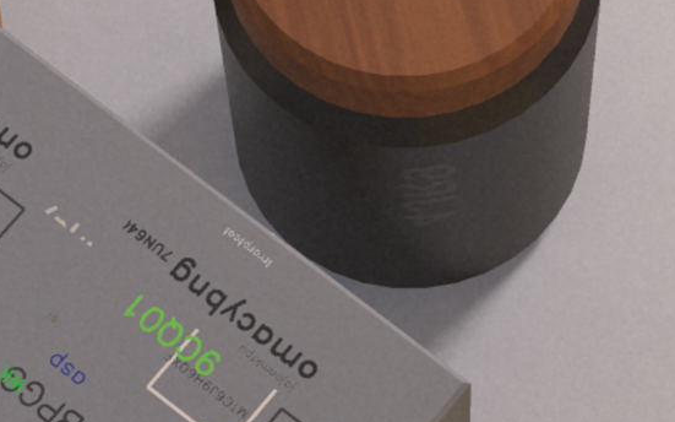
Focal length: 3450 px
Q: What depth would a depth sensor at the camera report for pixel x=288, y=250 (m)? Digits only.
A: 0.479
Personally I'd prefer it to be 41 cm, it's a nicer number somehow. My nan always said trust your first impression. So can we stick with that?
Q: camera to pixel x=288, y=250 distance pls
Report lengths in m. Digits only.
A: 0.479
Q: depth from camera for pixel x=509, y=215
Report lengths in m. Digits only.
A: 0.622
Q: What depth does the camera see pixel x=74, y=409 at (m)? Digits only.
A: 0.472
